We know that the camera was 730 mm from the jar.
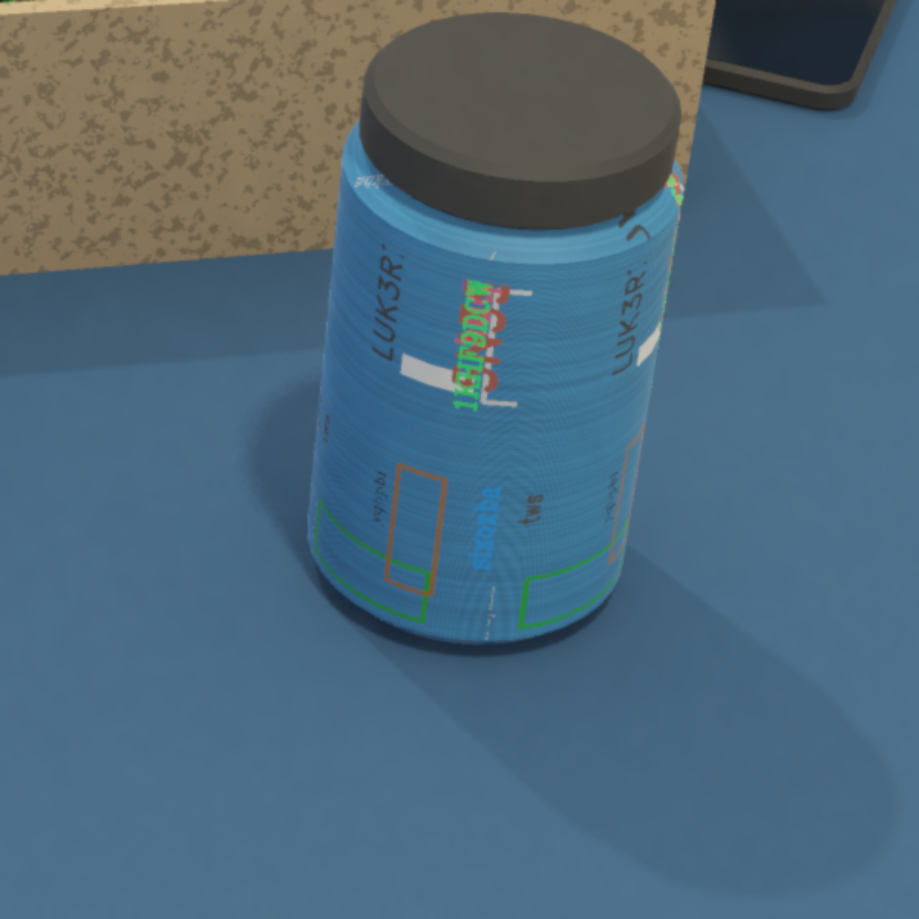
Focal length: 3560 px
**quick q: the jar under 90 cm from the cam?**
yes

